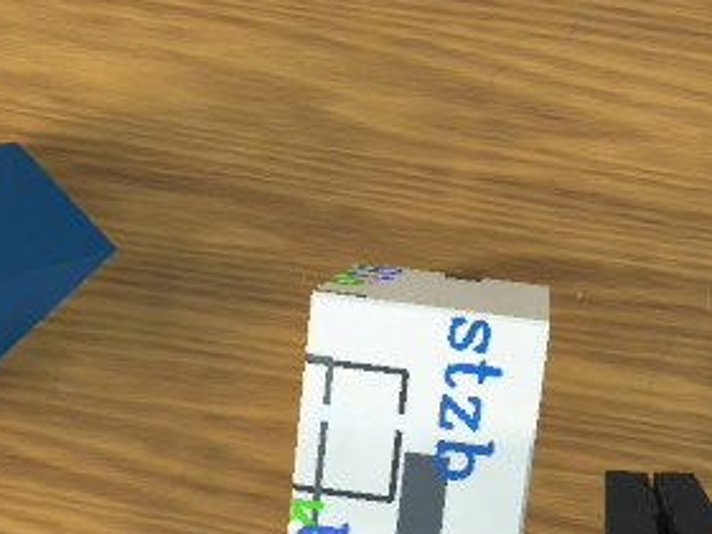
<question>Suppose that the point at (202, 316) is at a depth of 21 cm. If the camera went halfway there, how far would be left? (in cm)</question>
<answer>10.5 cm</answer>
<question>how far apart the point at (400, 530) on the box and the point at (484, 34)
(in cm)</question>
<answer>About 11.1 cm</answer>
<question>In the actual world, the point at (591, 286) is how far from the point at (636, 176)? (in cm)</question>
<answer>About 2.9 cm</answer>
